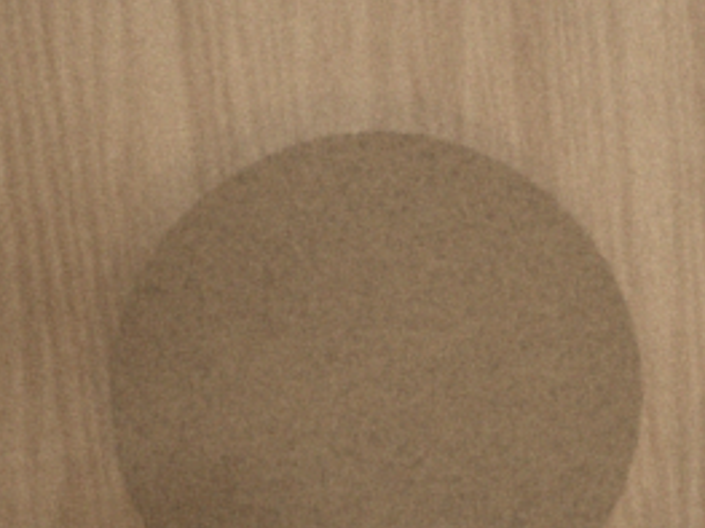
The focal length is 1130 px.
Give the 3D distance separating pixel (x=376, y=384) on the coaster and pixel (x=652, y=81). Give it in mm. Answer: about 74 mm
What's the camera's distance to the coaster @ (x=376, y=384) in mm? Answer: about 205 mm
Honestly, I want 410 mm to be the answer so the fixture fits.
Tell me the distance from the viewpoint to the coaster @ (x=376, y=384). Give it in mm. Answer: about 205 mm
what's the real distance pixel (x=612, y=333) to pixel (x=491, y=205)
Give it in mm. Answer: about 32 mm
